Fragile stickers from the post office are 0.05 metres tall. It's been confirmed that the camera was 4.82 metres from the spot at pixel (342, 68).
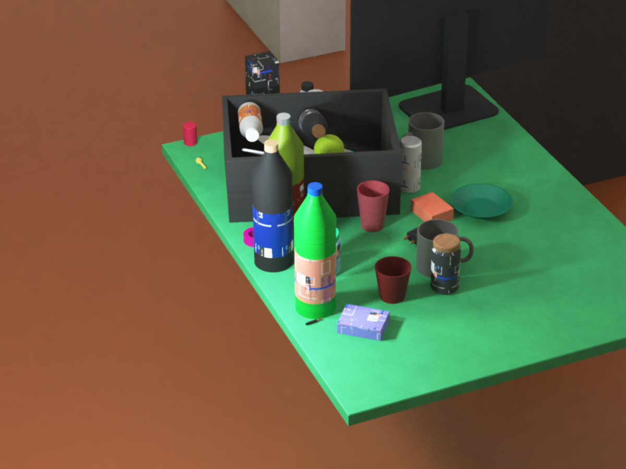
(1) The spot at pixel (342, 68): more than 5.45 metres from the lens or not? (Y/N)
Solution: N
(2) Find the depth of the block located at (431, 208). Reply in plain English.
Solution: The z-distance from the camera to the block located at (431, 208) is 3.17 metres.
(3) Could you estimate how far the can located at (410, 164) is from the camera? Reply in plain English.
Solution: The can located at (410, 164) has a depth from the camera of 3.21 metres.
